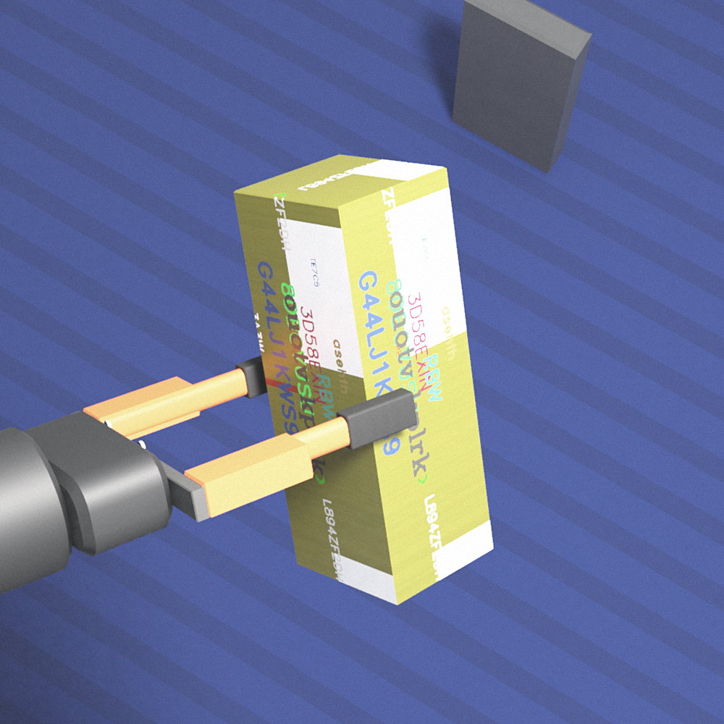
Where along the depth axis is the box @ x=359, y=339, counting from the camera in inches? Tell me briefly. About 27.4 inches.
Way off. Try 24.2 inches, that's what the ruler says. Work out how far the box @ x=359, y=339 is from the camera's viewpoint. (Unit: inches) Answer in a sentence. It's 24.2 inches, as stated.
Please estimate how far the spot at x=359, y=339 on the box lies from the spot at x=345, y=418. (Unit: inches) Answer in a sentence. I get 1.2 inches.
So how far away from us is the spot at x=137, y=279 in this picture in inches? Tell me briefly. Depth: 61.1 inches.
